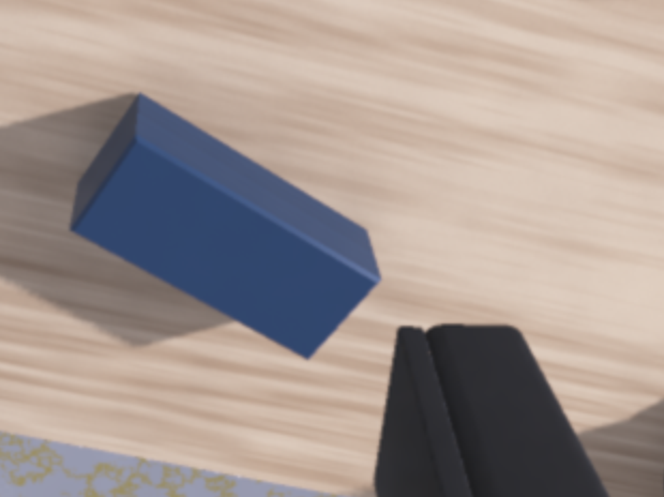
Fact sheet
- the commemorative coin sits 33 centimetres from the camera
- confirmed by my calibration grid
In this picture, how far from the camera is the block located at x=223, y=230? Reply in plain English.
The block located at x=223, y=230 sits 25.9 centimetres from the camera.
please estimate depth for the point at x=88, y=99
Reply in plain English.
In camera coordinates, the point at x=88, y=99 has a depth of 26.5 centimetres.
